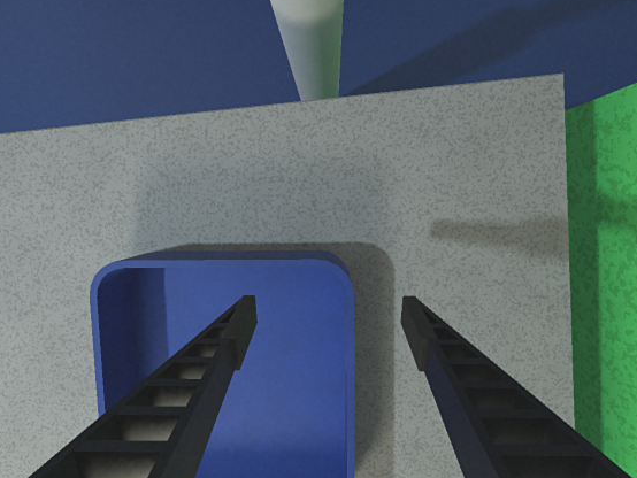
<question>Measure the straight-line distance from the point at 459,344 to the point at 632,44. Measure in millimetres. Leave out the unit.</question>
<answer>1358</answer>
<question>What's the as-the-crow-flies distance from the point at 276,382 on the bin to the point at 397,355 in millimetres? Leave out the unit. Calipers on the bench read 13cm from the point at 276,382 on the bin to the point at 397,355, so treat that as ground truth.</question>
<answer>130</answer>
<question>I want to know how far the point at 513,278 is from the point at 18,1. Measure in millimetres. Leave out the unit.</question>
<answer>1525</answer>
